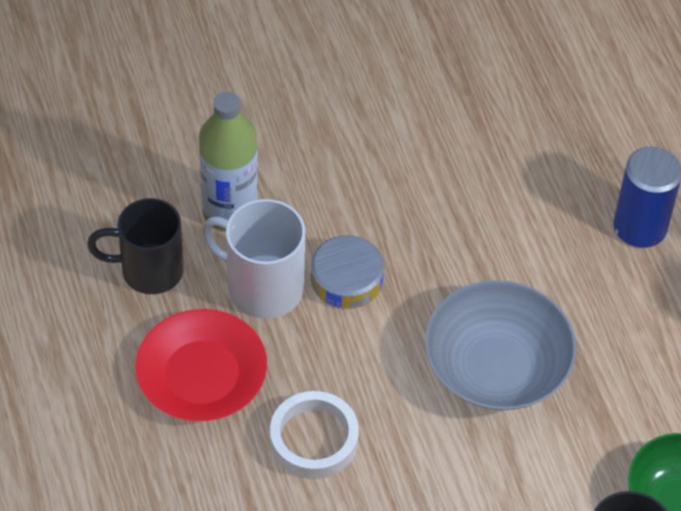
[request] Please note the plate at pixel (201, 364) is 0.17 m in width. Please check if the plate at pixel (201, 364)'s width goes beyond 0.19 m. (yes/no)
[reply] no
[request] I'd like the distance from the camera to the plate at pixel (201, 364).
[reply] 2.76 m
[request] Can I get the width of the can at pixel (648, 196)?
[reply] 0.07 m
